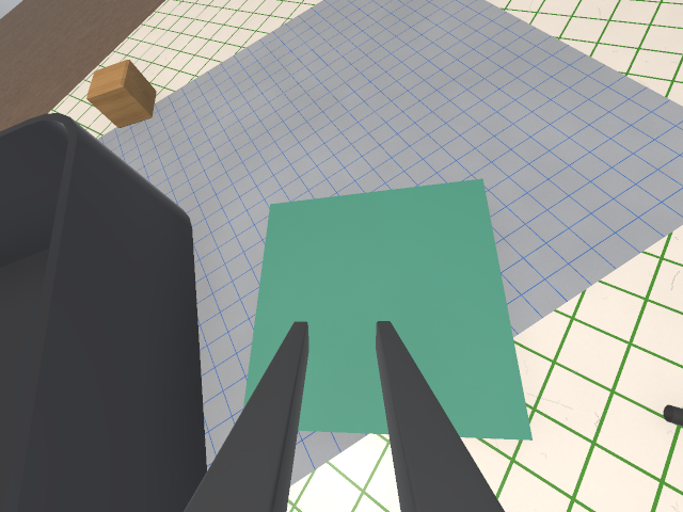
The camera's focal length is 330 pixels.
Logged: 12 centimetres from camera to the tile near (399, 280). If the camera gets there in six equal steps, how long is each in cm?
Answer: Going by the figure you gave, it's 2 centimetres.
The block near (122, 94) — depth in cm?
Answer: 19 centimetres.
